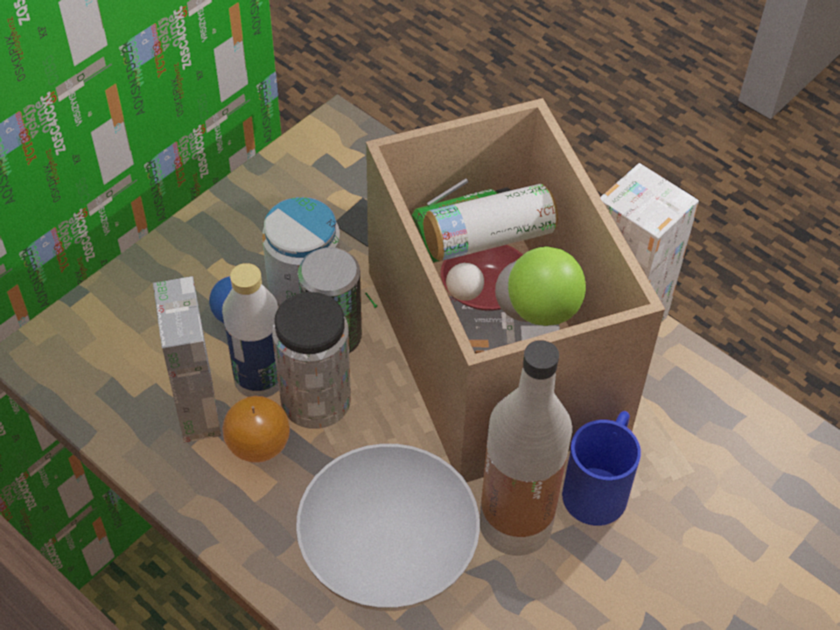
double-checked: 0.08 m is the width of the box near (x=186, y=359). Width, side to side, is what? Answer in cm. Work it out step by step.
Physical size = 8.0 cm (from the question)
So the width is 8.0 cm.
